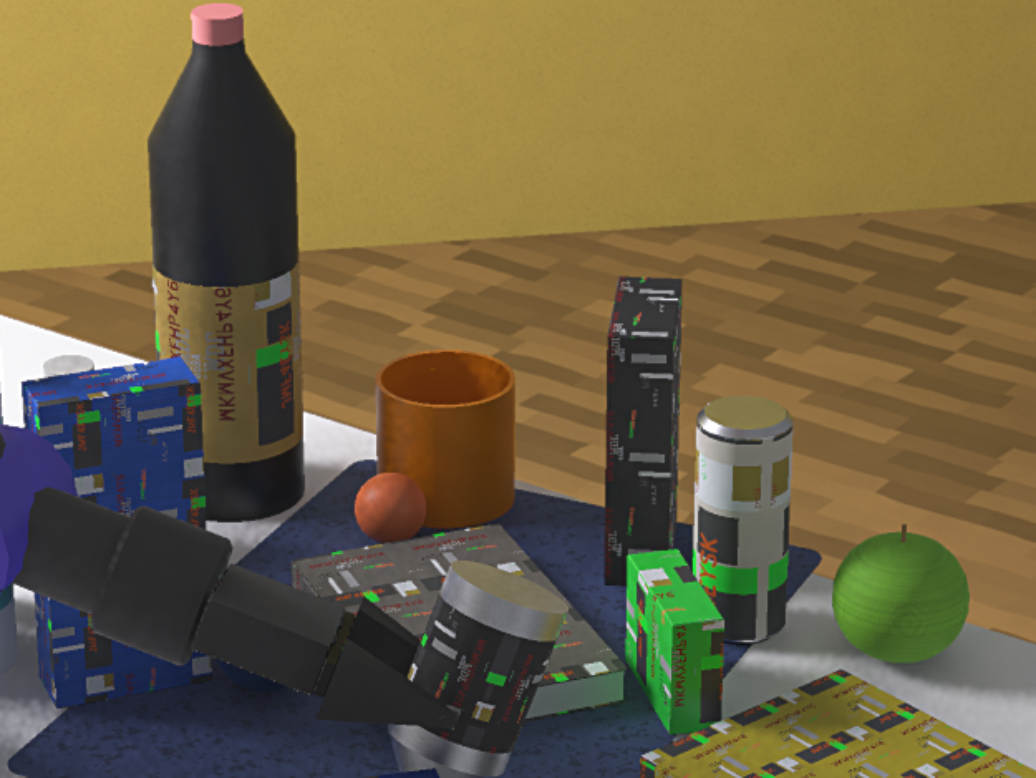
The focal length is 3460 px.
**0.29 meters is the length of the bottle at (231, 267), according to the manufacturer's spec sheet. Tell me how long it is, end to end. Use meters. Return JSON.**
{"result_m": 0.29}

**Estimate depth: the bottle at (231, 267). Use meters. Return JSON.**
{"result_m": 1.87}

